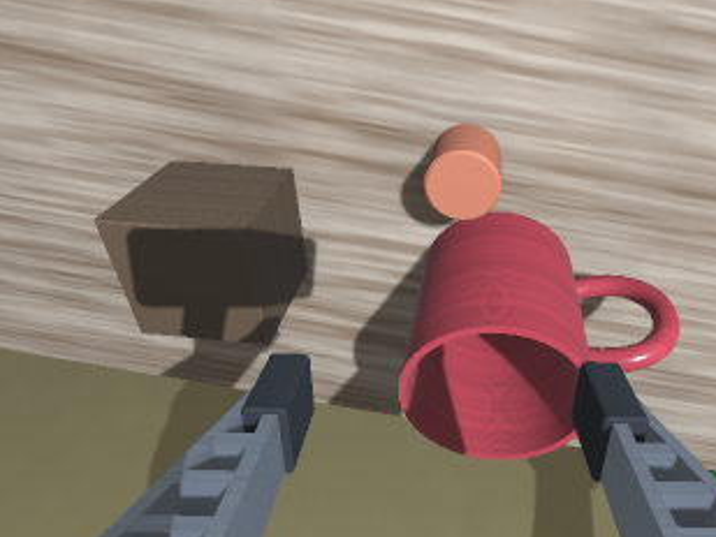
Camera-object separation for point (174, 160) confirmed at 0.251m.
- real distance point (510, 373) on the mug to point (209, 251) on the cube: 0.145m.
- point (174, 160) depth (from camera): 0.251m.
